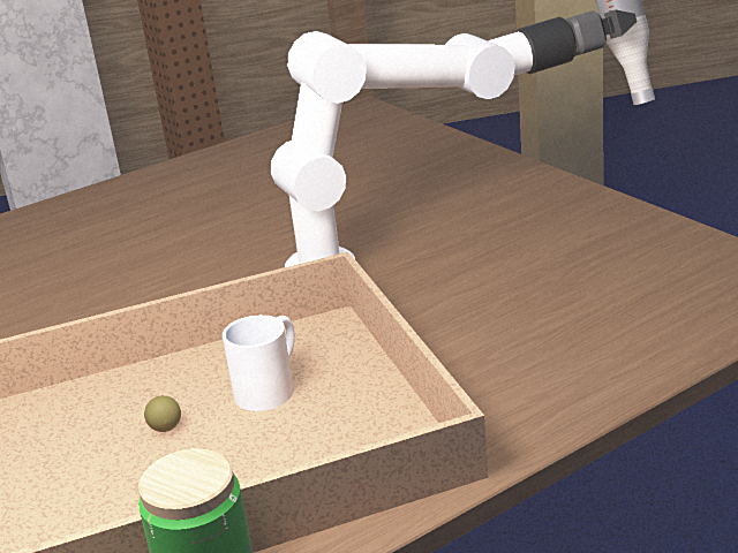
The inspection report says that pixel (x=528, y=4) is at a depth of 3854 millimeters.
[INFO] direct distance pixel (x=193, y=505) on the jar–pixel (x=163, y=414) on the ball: 399 millimeters
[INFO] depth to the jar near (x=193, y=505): 1111 millimeters
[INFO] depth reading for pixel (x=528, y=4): 3854 millimeters
